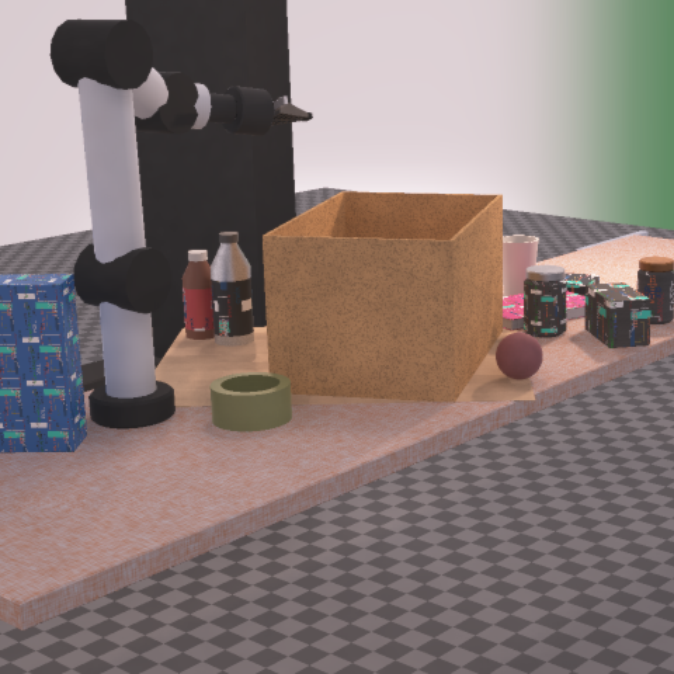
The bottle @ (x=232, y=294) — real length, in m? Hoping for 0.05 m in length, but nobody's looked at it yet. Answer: 0.17
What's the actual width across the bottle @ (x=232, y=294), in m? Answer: 0.06
